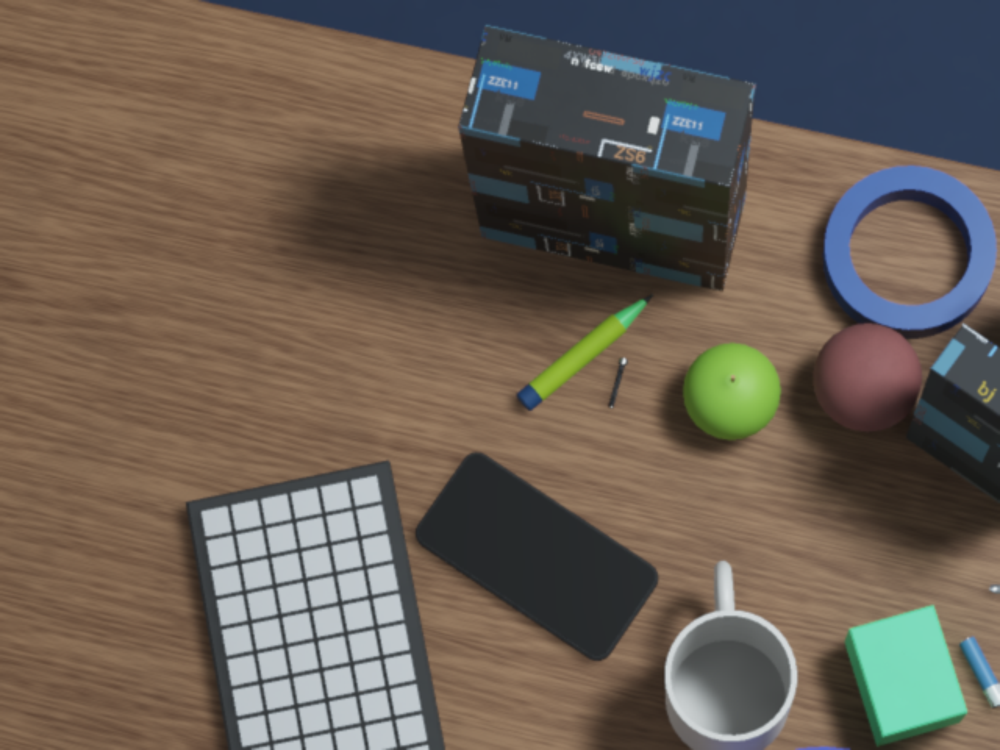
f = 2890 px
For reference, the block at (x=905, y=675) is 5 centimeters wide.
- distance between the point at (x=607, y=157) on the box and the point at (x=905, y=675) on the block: 33 centimeters
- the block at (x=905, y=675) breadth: 5 centimeters
